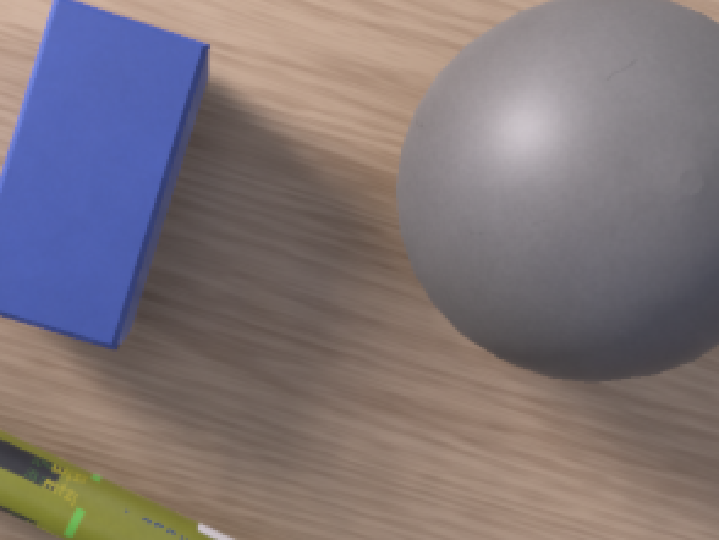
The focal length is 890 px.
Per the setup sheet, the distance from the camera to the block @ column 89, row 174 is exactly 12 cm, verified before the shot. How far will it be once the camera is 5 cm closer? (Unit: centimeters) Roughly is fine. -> 7 cm
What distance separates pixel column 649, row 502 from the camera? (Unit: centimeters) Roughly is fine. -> 16 cm
